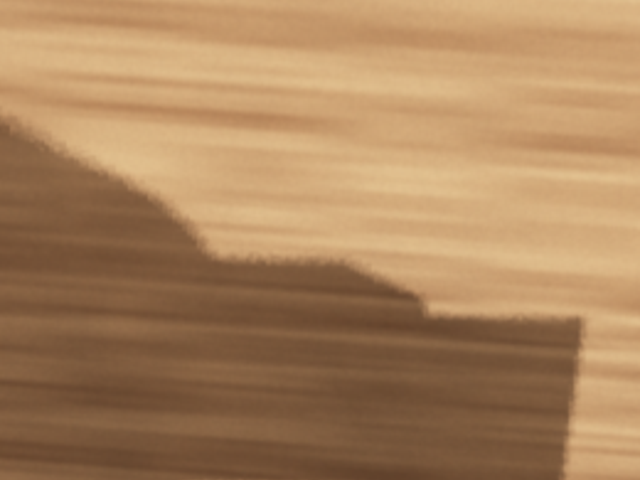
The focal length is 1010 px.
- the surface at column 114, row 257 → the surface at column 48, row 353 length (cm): 2
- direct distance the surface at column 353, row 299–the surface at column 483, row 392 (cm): 2.6
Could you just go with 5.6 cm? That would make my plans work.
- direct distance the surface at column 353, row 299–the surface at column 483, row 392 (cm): 2.6
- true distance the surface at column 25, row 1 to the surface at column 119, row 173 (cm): 2.6
